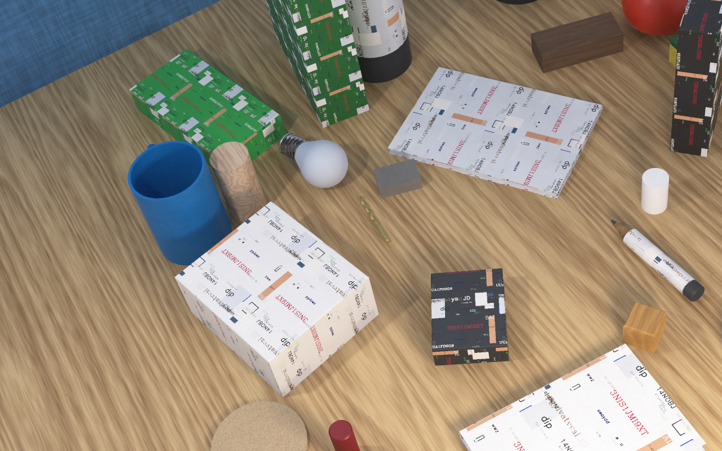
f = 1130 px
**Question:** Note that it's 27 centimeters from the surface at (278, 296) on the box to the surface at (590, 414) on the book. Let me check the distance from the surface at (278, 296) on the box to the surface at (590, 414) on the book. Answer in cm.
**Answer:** 27 centimeters

